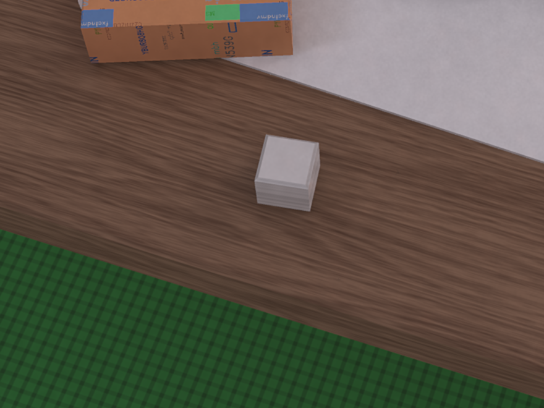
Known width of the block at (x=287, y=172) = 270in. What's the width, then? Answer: 270in can't be right. It looks like about 0.9in.
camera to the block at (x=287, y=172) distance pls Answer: It's about 22.4in away.
